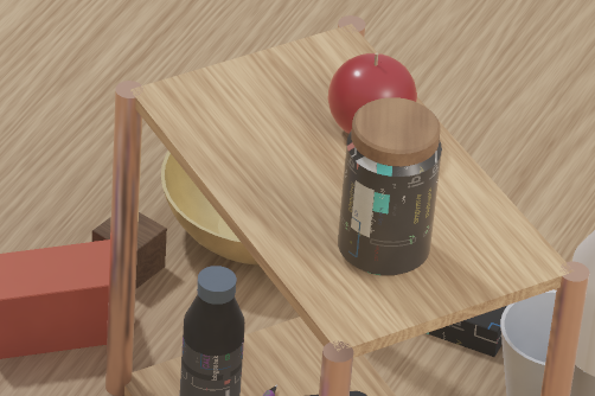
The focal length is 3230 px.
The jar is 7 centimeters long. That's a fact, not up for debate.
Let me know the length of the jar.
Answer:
7 centimeters
